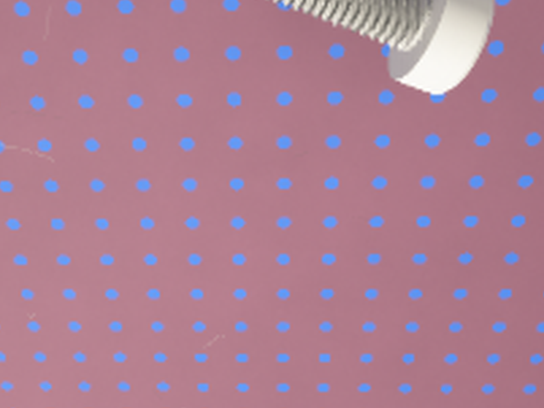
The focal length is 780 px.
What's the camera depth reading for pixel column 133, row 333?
268 mm
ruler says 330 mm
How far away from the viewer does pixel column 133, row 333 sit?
330 mm
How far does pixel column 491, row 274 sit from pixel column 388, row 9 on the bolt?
132 mm
